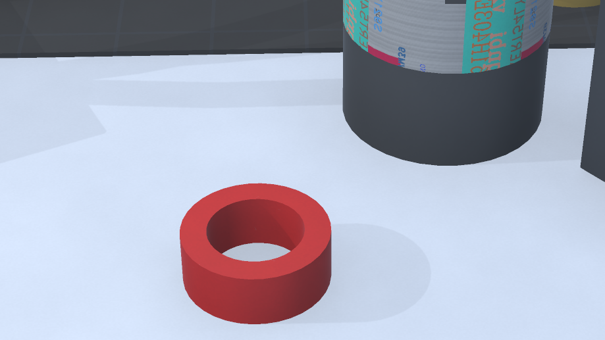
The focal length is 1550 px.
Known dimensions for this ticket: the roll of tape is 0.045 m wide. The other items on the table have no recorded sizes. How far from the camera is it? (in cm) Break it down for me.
Real size = 4.5 cm (as stated)
Opposite edges: (181, 253), (330, 253)
Size in pixels = 330 - 181 = 149 px
Depth = focal length · real size / size in pixels = 1550 · 4.5 / 149 = 46.8 cm
